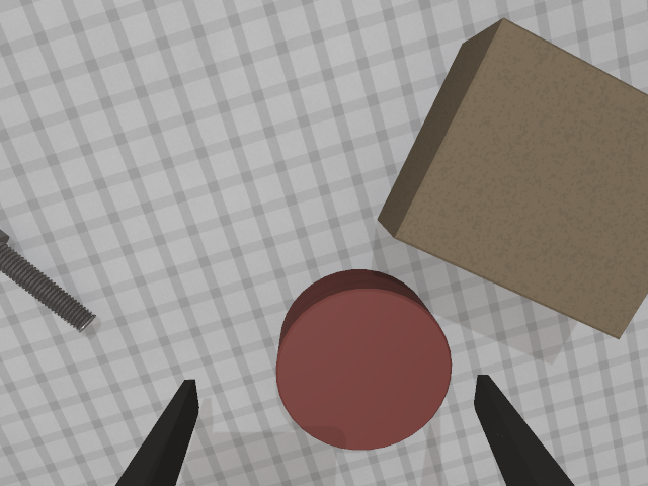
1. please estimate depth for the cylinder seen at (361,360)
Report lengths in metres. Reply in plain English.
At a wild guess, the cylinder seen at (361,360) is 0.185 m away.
The range from the camera to the cylinder seen at (361,360) is 0.149 m.
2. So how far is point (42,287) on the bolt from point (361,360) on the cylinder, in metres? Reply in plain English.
In the real scene, point (42,287) on the bolt and point (361,360) on the cylinder are separated by 0.109 m, point to point.
